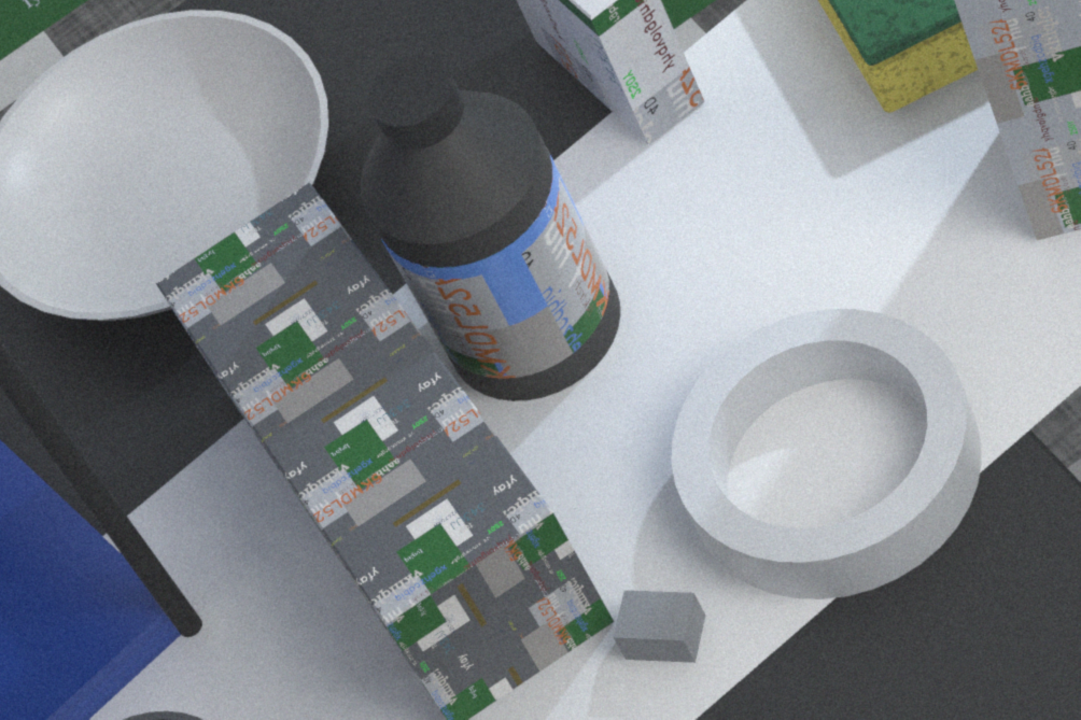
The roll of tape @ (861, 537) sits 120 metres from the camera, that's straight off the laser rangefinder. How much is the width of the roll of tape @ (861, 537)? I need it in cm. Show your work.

120 metres can't be right, so I'll go by the picture.
Distance from the camera: about 128.6 cm
Opposite edges: (689, 514), (965, 393)
Size in pixels = sqrt((965 - 689)^2 + (514 - 393)^2) = 301 px
Focal length: about 3810 px
True size = distance from the camera * size in pixels / focal length = 128.6 * 301 / 3810 = 10.2 cm
